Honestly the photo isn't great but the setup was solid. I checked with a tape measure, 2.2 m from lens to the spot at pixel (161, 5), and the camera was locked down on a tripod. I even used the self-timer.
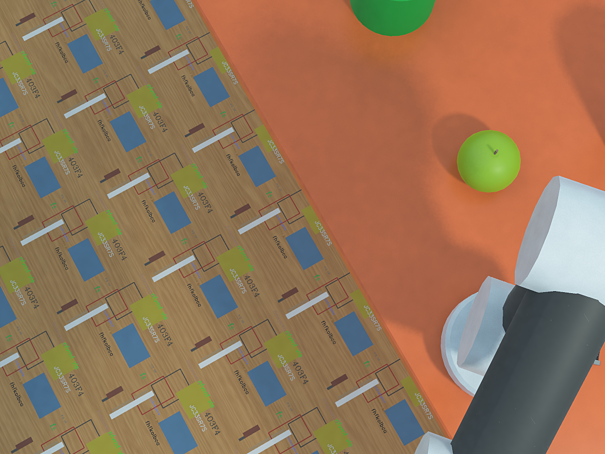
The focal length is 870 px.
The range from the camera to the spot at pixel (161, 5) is 2.2 m.
